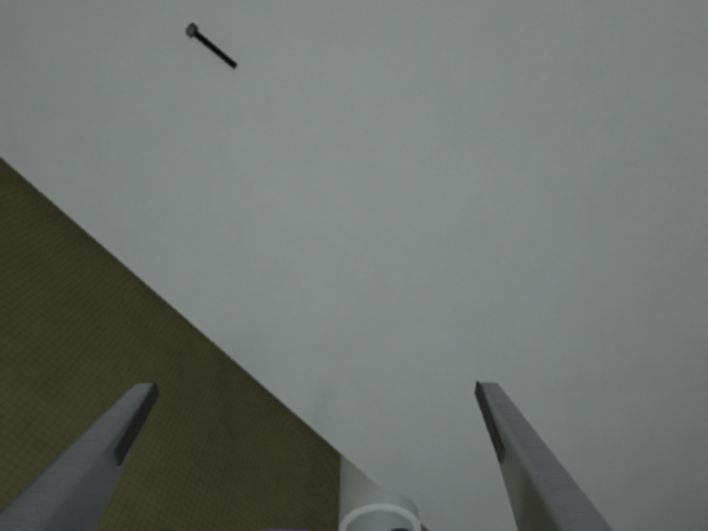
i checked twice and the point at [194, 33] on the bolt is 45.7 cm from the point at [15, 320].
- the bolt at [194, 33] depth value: 25 cm
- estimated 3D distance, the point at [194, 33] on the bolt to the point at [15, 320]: 45.7 cm
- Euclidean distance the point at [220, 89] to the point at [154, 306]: 55.3 cm
